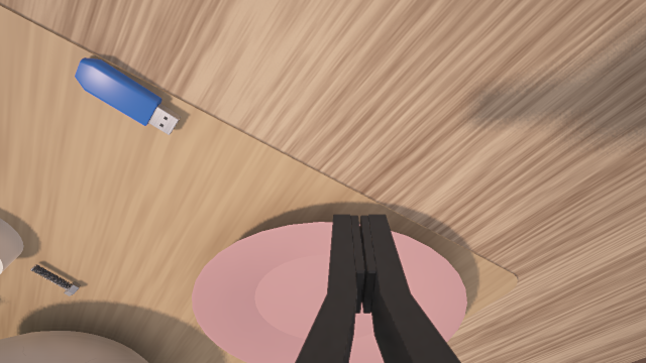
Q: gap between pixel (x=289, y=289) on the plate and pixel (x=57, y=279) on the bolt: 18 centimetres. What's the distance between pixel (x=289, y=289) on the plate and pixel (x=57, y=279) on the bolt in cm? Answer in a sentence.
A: You said it's 18 cm.
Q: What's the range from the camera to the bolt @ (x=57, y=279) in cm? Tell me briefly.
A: Depth: 25.3 cm.
